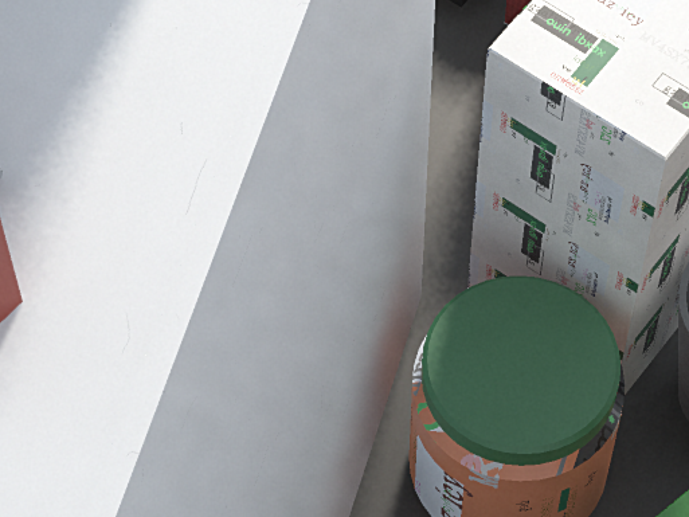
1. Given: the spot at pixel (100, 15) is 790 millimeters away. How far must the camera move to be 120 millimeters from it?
670 millimeters
